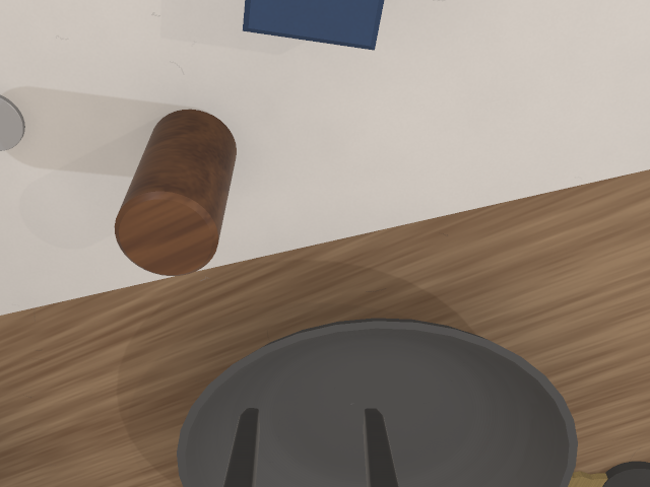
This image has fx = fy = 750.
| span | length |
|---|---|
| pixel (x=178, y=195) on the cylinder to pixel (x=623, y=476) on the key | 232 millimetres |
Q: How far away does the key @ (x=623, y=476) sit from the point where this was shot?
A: 310 millimetres.
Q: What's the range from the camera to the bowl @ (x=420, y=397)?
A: 282 millimetres.
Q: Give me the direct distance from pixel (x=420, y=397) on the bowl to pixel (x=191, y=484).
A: 91 millimetres.
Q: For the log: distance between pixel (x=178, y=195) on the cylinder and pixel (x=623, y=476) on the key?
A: 232 millimetres.
